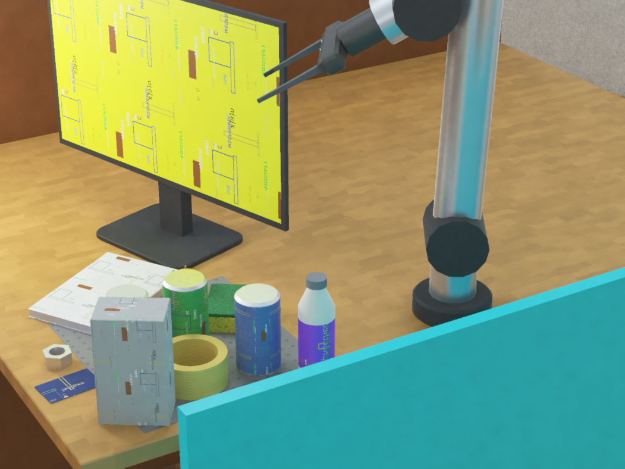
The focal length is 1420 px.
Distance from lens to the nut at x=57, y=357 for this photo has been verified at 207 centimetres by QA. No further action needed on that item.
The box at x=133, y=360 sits 190 centimetres from the camera.
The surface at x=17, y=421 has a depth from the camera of 312 centimetres.
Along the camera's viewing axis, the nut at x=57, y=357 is 207 centimetres out.
